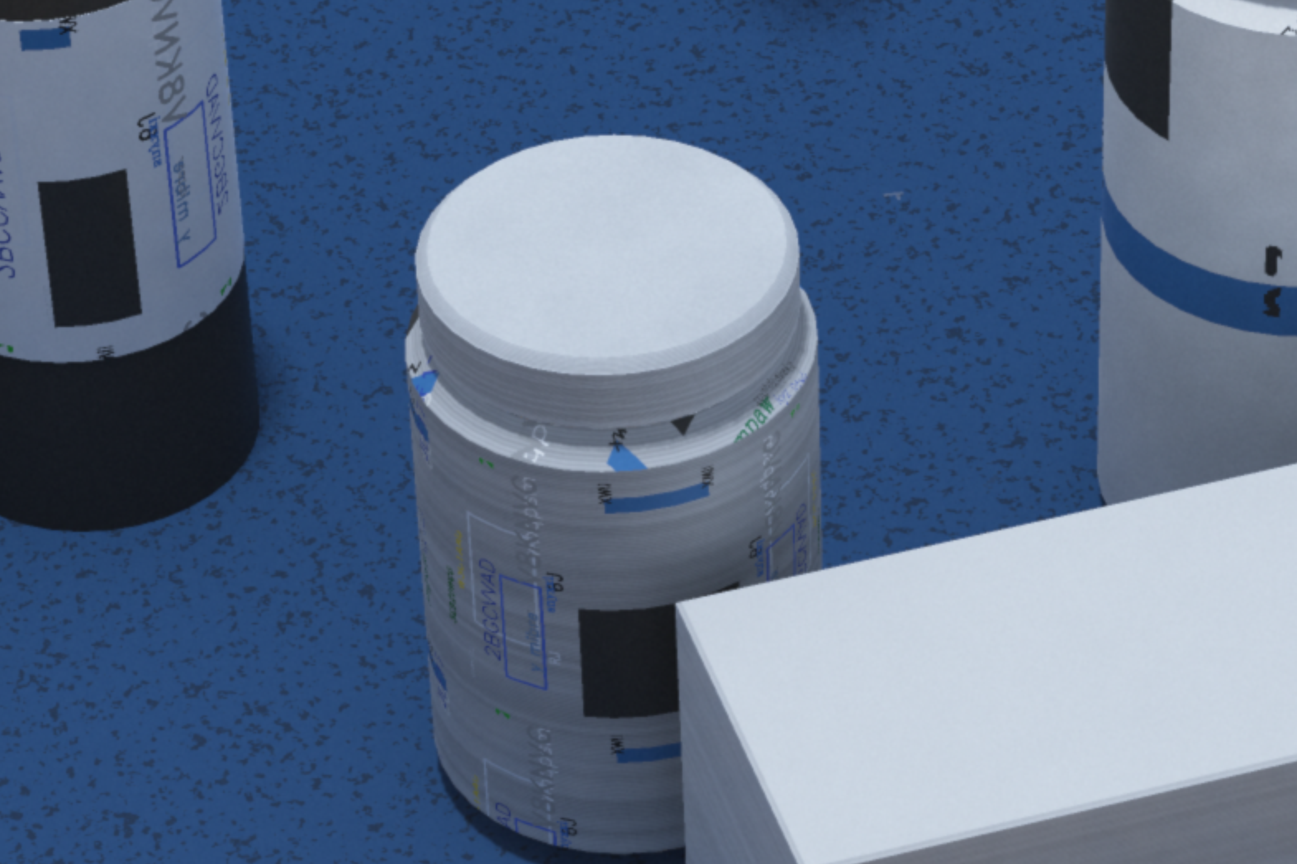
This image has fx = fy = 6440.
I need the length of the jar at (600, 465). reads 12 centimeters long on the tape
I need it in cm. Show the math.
Actual span ≈ 12.0 cm (given)
No estimate is needed, so the answer is 12.0 cm.
